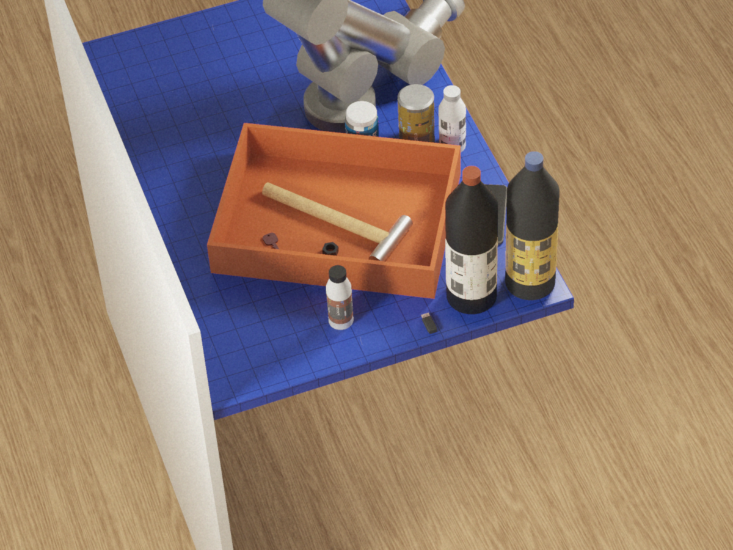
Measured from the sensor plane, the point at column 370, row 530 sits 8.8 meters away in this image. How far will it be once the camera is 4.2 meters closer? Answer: 4.6 meters.
